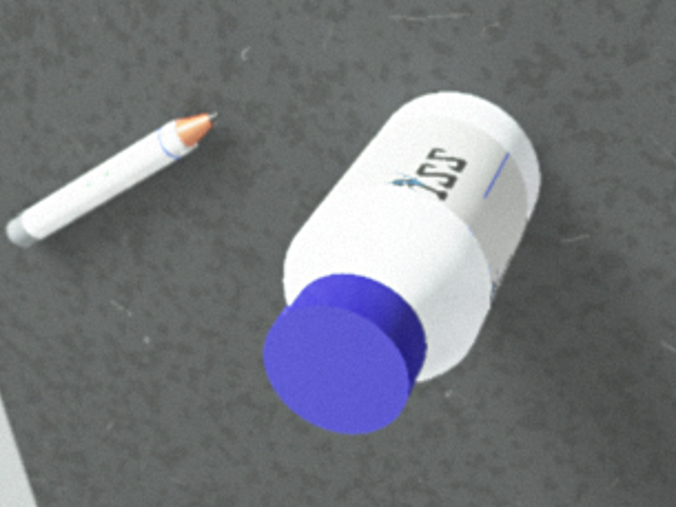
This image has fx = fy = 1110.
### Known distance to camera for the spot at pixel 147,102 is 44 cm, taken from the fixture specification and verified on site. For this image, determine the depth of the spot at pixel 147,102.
44 cm

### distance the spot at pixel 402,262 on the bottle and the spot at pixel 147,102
around 17.1 cm

